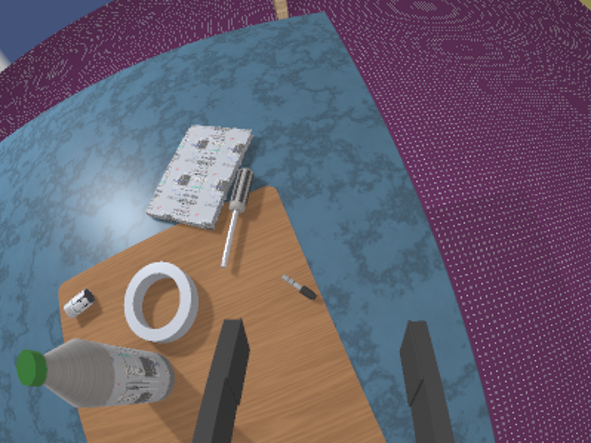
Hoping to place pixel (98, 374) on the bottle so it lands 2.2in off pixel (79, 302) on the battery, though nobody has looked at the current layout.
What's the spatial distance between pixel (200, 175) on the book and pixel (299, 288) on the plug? I get 9.2in.
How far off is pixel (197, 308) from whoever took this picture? 16in, roughly.
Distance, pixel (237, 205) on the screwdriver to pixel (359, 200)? About 6.6in.
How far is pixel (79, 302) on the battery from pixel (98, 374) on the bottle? It comes to 9.1in.
